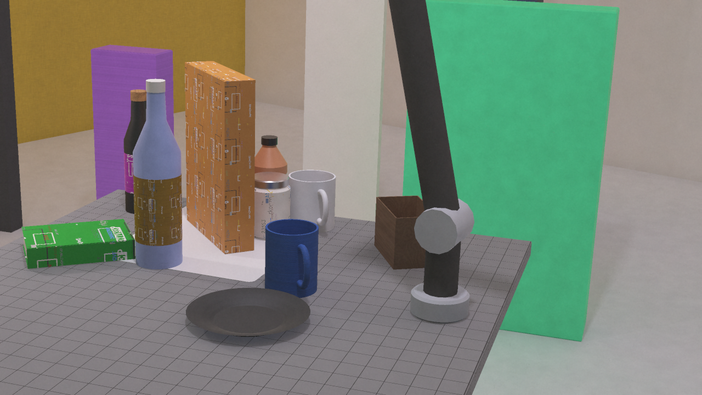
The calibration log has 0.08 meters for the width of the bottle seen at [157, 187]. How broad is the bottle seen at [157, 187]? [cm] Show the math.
Real size = 8.0 cm (as stated)
So the width is 8.0 cm.
